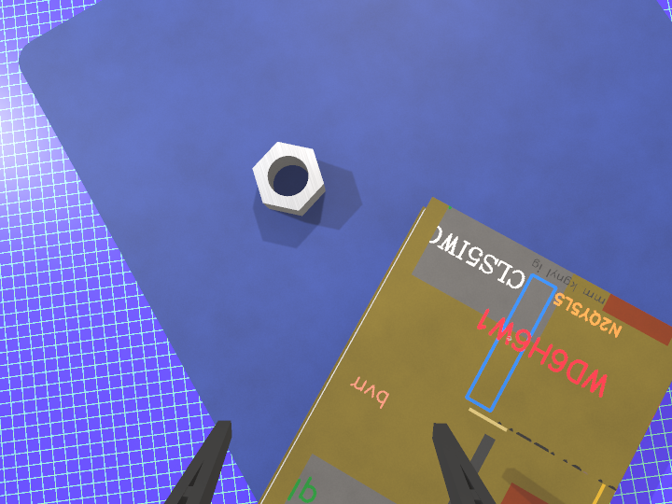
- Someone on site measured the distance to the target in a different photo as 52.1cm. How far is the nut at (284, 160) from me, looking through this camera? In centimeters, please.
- It's about 26.6cm away.
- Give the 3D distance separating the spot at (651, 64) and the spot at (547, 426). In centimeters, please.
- It's about 23.8cm.
